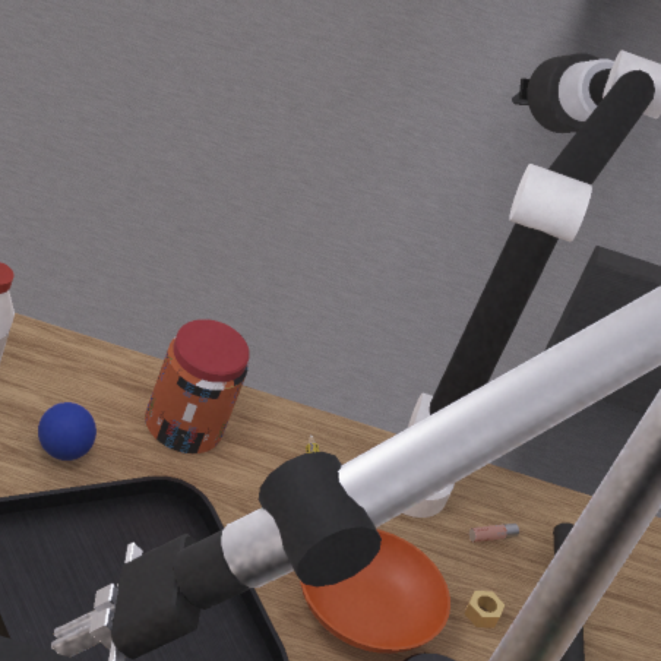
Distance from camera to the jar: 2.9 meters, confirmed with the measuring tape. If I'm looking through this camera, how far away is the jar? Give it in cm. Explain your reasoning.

Distance = 290.0 cm (your figure)
So the depth is 290.0 cm.
